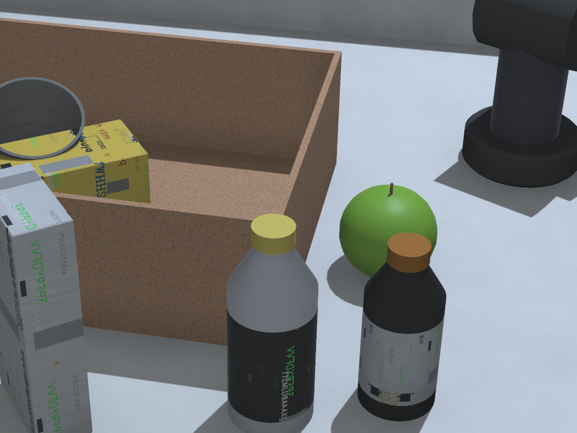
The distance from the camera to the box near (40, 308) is 0.784 m.
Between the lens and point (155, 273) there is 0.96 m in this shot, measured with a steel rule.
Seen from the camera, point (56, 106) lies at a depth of 1.157 m.
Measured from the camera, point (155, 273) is 0.96 m away.
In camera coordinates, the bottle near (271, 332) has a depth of 0.842 m.
